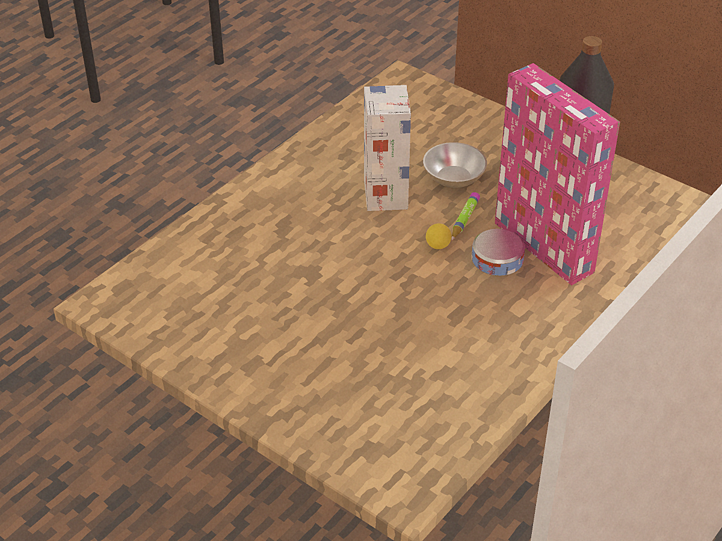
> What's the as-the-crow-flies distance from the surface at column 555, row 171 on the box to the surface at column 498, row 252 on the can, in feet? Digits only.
0.6
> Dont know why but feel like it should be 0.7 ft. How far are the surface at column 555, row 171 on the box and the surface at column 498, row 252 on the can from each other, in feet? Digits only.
0.6
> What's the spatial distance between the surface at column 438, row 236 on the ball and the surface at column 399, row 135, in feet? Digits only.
0.6
